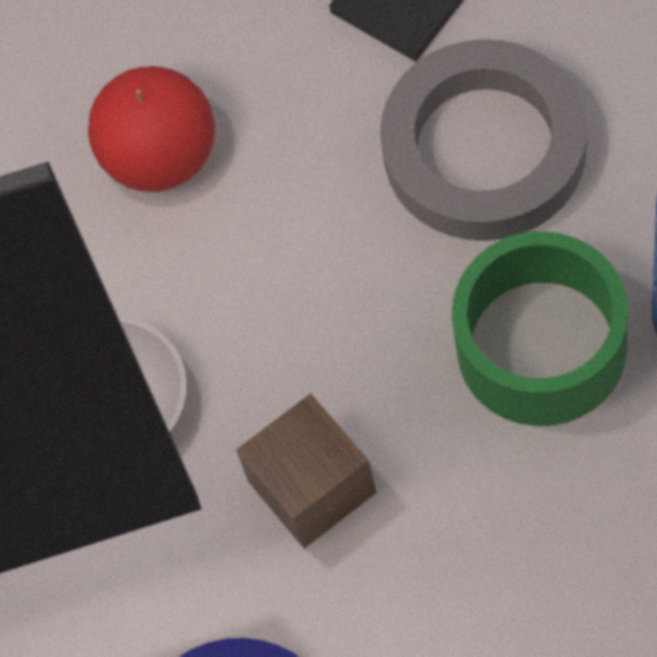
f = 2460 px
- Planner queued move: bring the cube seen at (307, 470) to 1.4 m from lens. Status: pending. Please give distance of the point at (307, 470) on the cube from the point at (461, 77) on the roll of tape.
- 0.26 m
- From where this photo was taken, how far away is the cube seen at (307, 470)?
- 1.25 m
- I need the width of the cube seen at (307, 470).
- 0.05 m
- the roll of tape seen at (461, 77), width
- 0.11 m
